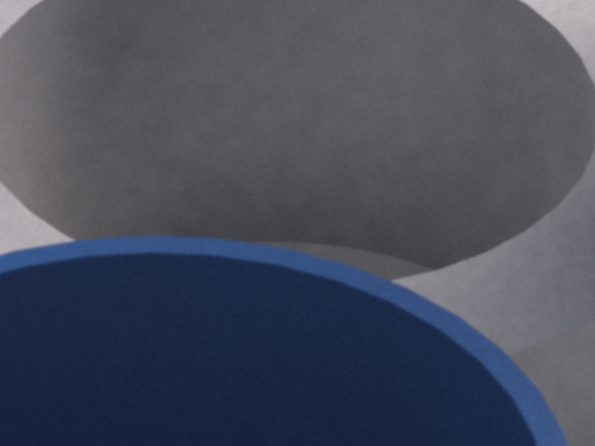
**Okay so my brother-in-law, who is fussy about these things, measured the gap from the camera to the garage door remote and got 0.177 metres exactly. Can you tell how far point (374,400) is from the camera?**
About 0.461 metres.

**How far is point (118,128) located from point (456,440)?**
About 0.136 metres.

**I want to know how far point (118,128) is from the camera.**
About 0.579 metres.

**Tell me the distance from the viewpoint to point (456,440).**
About 0.454 metres.

